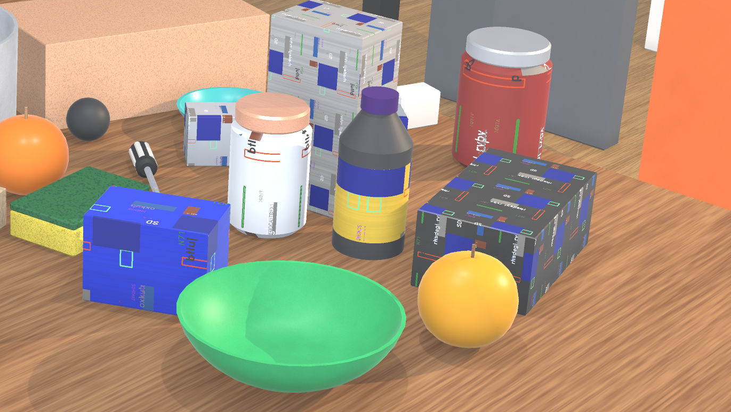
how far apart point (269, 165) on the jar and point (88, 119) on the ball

About 25 centimeters.

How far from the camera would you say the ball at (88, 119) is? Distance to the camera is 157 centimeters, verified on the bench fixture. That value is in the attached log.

No need to estimate: it's 157 centimeters.

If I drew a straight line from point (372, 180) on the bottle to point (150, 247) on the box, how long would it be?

Straight line: 20 centimeters.

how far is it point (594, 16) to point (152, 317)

234 centimeters

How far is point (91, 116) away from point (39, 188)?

I get 14 centimeters.

